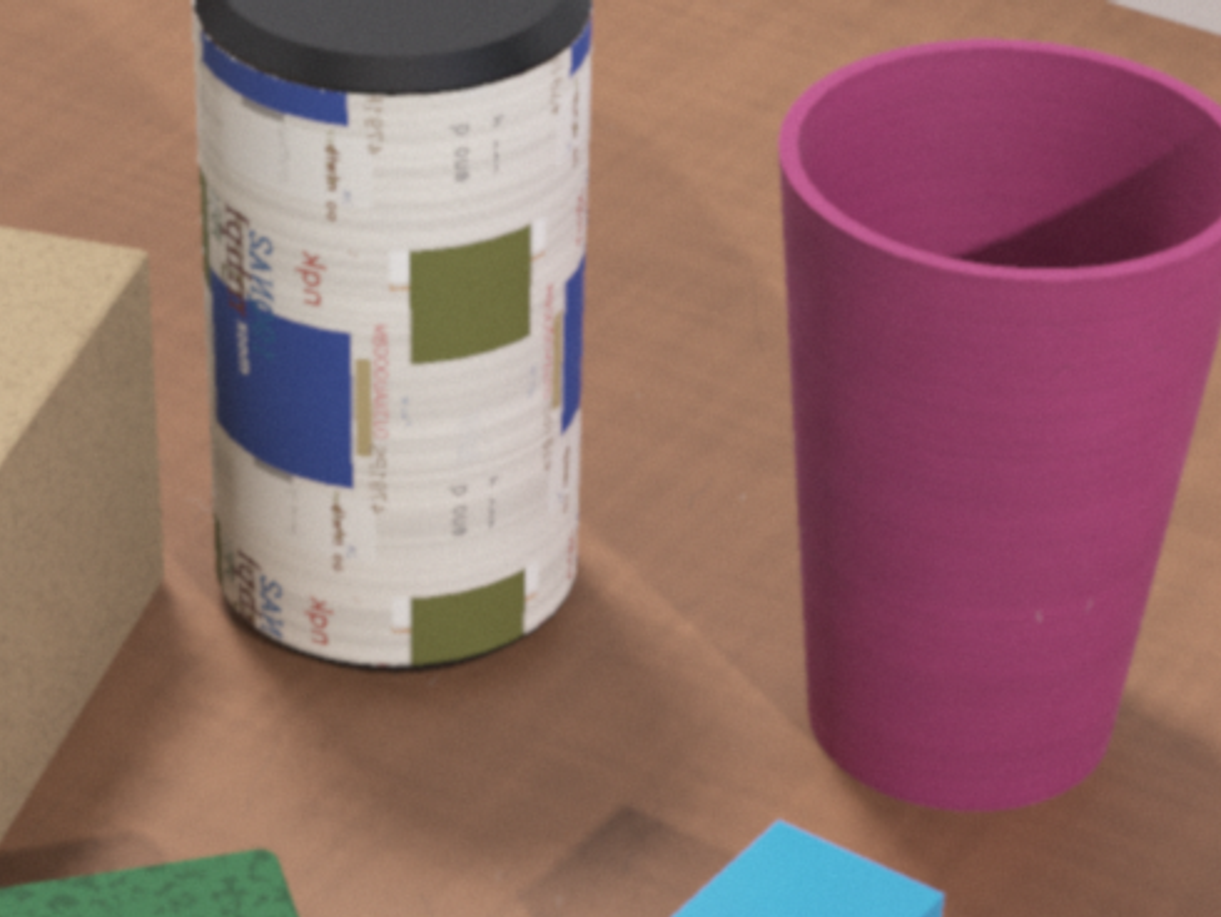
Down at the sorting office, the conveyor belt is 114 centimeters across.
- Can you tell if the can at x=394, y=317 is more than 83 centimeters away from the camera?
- No
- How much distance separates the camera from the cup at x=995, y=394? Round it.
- 63 centimeters
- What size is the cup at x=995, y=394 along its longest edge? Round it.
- 13 centimeters
